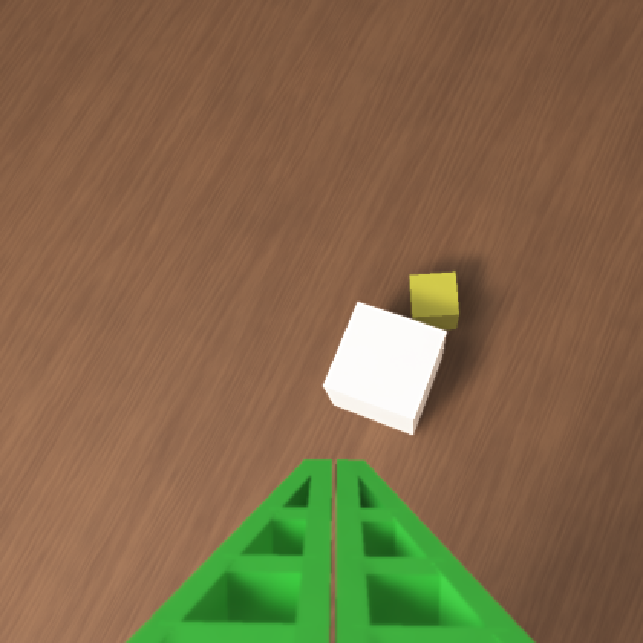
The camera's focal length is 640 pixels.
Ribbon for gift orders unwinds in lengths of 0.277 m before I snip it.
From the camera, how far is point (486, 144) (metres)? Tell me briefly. Somewhere near 0.466 m.
